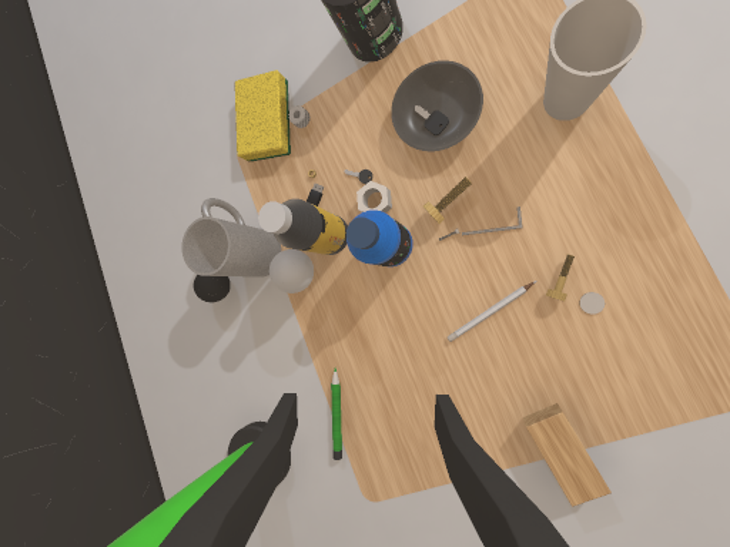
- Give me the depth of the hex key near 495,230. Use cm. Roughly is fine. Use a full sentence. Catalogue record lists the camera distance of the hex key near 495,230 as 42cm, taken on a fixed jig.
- The distance from the camera to the hex key near 495,230 is 42cm.
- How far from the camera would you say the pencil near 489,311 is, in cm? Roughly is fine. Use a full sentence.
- The camera sees the pencil near 489,311 at a depth of 42cm.
